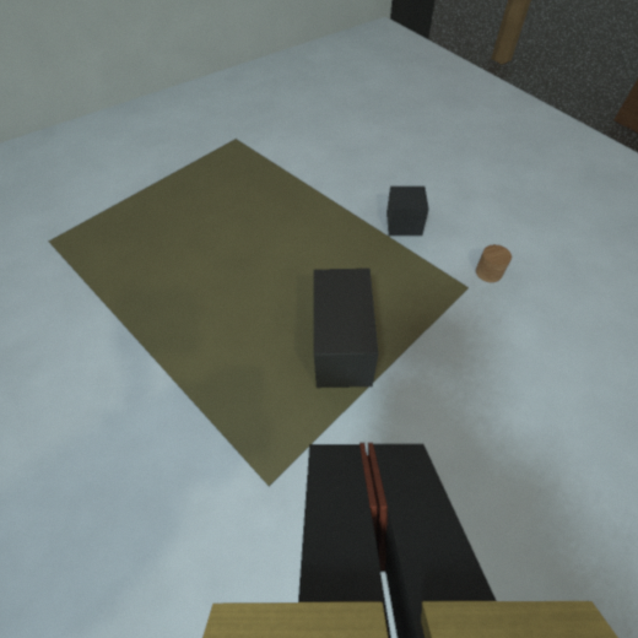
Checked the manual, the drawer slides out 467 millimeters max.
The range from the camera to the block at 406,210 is 415 millimeters.
